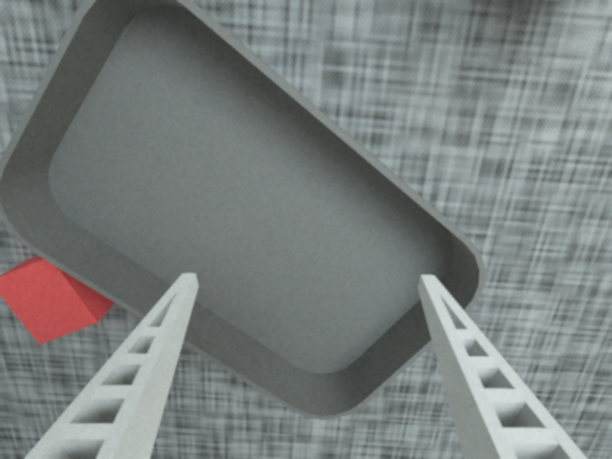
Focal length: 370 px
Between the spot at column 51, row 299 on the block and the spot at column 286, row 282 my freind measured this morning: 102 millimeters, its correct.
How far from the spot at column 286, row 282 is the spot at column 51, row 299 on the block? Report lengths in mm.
102
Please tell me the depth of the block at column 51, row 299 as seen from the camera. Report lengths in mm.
160
